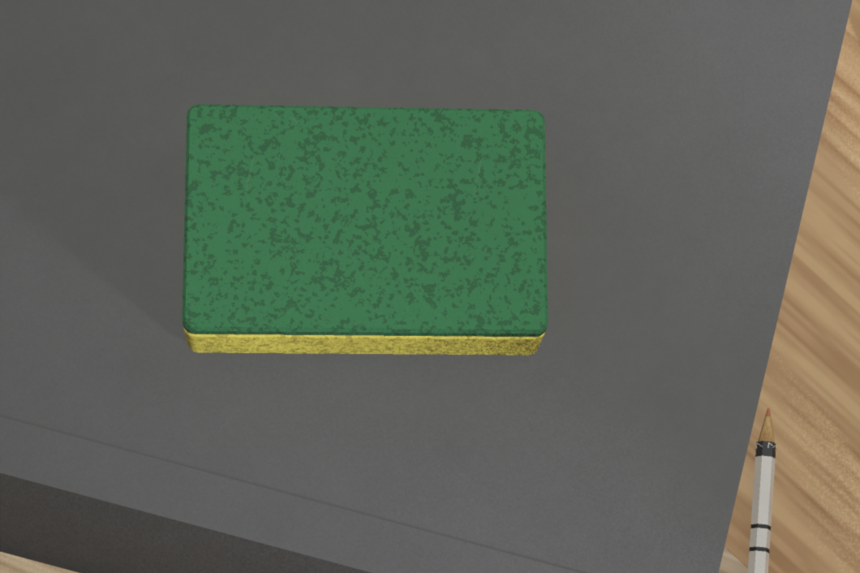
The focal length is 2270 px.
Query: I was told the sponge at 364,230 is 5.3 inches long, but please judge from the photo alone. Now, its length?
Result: Roughly 4.2 inches.
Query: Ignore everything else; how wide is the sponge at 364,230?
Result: Roughly 2.9 inches.
